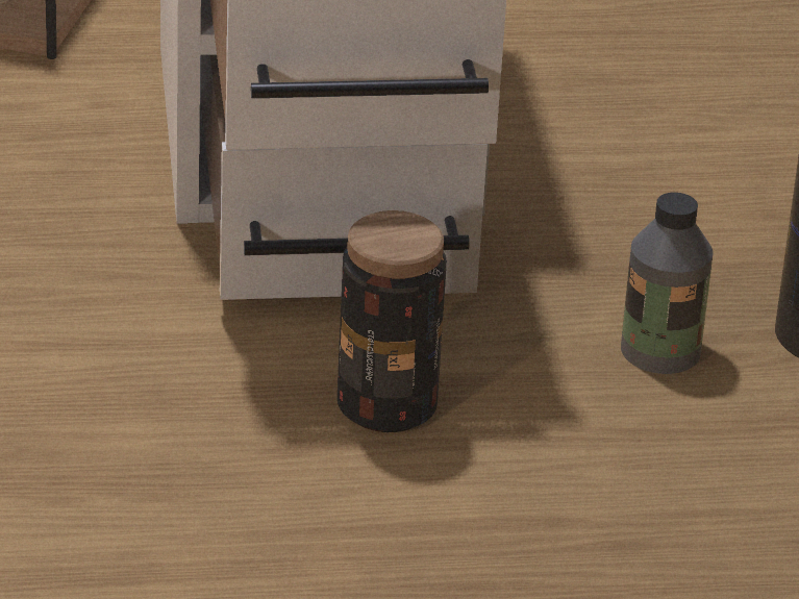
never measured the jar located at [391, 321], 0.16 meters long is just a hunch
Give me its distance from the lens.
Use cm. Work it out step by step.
Physical size ≈ 16.1 cm
Opposite edges: (384, 432), (397, 210)
Size in the image = √((397 − 384)² + (432 − 210)²) = 222 px
Focal length ≈ 2890 px
Distance = focal length × physical size / size in the image = 2890 × 16.1 / 222 = 209.6 cm
